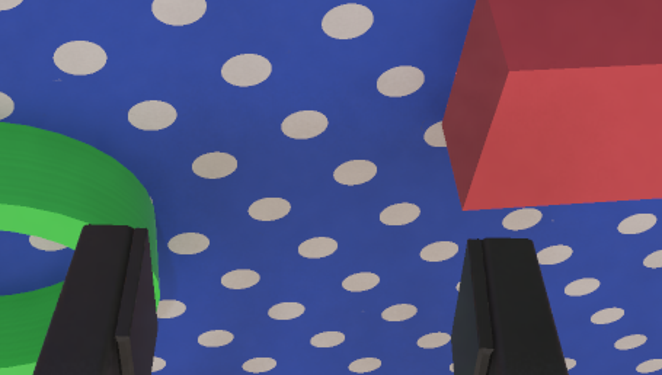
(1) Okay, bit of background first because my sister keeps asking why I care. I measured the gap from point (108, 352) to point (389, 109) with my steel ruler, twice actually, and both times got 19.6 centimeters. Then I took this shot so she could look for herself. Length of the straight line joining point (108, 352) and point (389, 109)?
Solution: 19.6 centimeters
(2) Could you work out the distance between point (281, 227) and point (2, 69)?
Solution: 10 centimeters
